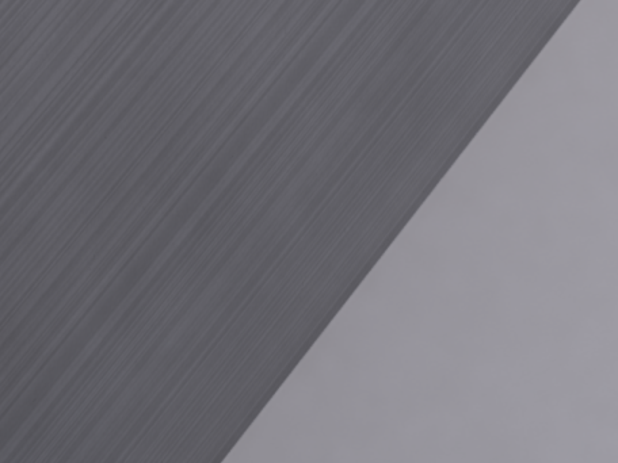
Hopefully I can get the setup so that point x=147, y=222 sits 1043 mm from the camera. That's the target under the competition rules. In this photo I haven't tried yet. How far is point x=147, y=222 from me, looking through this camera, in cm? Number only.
106.5
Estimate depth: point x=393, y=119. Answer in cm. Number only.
115.2
